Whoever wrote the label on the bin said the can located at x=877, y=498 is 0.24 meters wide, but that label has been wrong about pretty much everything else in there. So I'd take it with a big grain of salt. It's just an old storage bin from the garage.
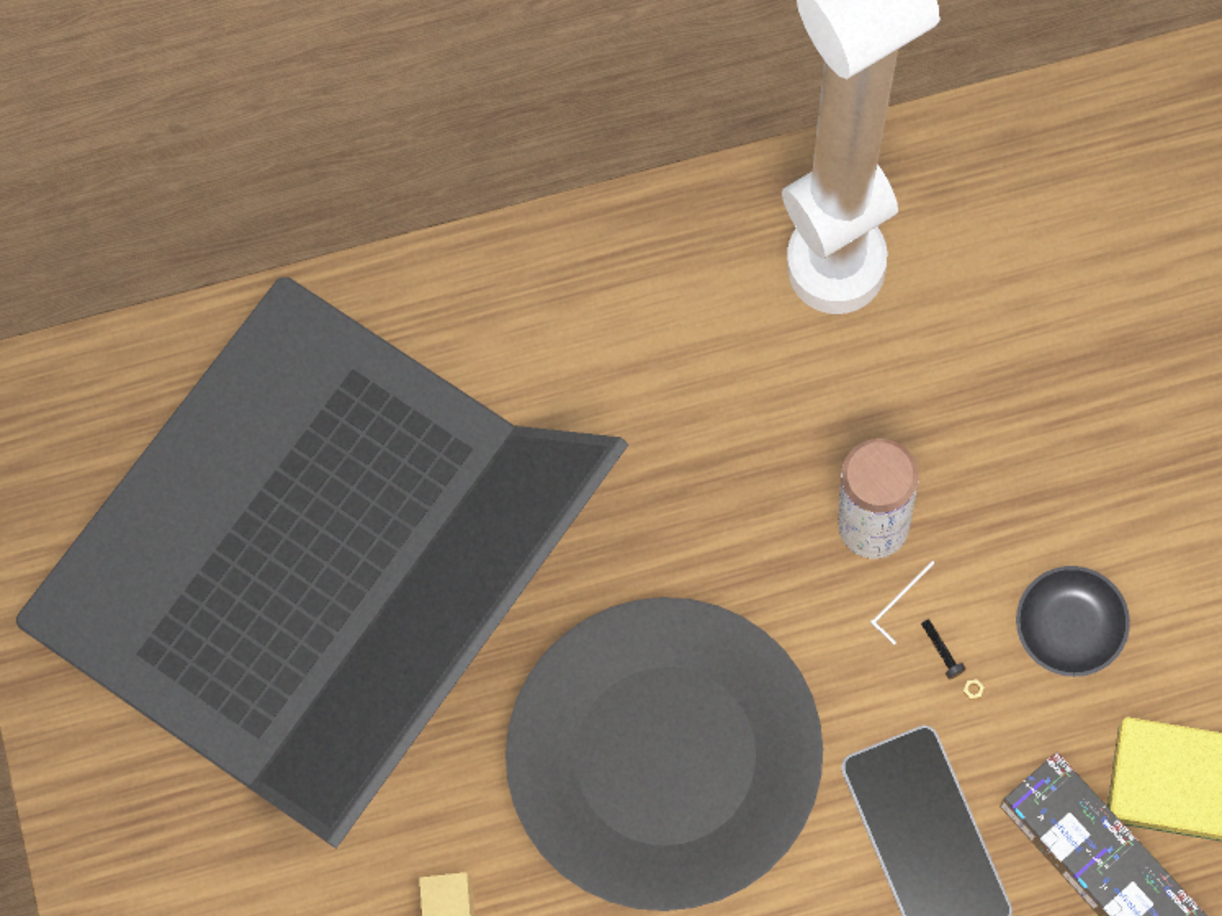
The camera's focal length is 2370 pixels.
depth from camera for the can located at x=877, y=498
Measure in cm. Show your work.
Physical span ≈ 5.0 cm
Opposite edges: (840, 494), (913, 503)
Span in pixels = √((913 − 840)² + (503 − 494)²) = 74 px
Distance = focal length × physical span / span in pixels = 2370 × 5.0 / 74 = 160.1 cm
